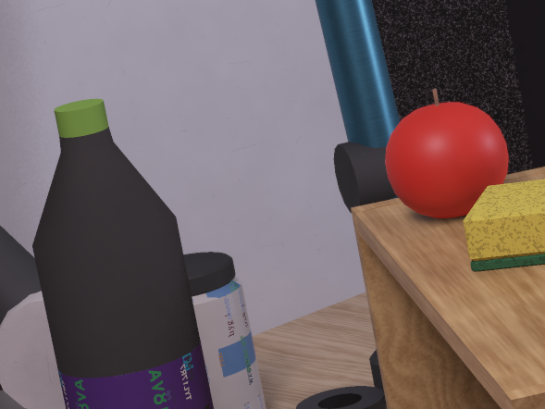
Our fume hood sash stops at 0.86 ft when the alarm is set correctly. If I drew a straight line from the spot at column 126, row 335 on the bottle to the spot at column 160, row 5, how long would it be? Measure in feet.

1.9

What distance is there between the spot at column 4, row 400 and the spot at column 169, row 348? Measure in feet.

1.6

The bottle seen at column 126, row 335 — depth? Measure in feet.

5.2

